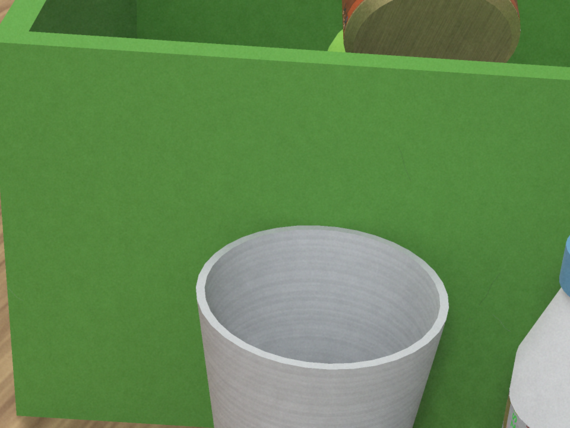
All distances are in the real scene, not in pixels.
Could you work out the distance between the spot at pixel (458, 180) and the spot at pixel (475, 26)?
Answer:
roughly 8cm
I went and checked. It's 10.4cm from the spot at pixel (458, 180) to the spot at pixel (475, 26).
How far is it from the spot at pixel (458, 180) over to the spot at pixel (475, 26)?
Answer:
10.4cm
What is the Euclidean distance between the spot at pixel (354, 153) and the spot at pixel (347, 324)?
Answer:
roughly 9.1cm
